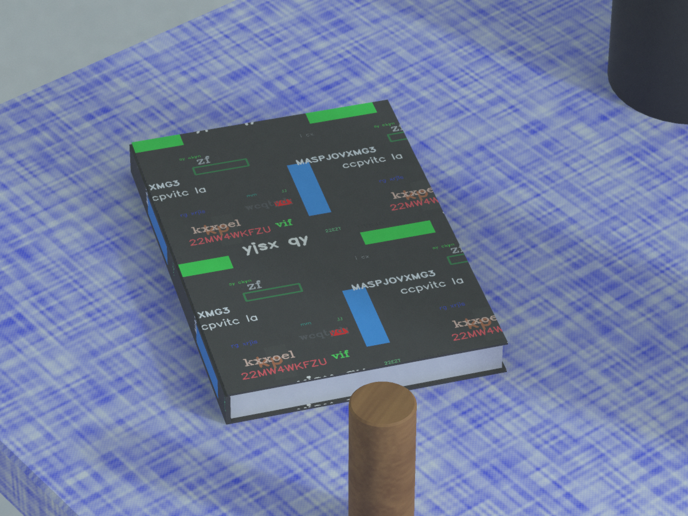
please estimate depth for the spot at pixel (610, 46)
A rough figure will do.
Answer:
1.4 m
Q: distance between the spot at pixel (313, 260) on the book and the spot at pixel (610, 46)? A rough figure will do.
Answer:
0.2 m
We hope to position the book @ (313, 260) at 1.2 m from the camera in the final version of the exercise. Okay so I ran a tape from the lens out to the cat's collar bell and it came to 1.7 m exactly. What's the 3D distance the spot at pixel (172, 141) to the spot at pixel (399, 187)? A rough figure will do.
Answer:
0.1 m
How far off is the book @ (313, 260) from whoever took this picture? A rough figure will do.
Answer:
1.3 m
